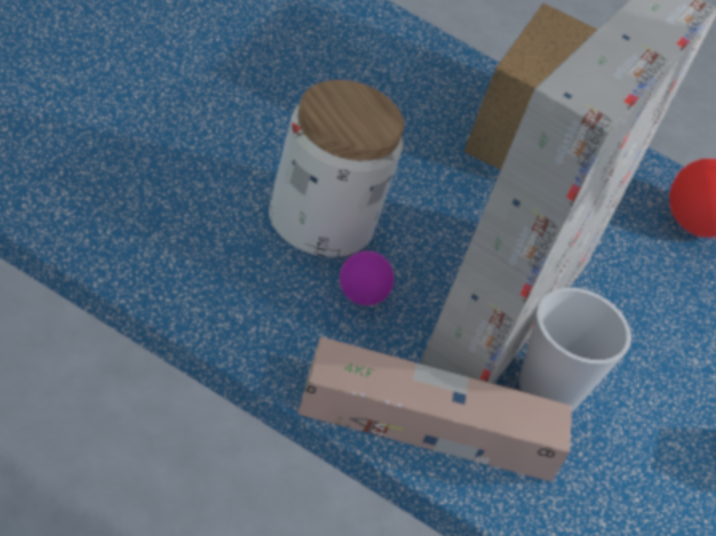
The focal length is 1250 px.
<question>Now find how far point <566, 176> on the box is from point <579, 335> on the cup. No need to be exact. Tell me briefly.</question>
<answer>Estimated: 0.22 m.</answer>
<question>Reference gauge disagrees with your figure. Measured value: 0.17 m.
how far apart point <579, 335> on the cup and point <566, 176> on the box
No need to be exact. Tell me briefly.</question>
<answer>Using the given value, 0.17 m.</answer>
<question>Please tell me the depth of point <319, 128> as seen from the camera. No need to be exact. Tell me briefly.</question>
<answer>That's 0.73 m.</answer>
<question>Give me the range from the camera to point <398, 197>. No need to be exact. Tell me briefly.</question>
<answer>Depth: 0.85 m.</answer>
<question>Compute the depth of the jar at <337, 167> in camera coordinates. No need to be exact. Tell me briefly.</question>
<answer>That's 0.74 m.</answer>
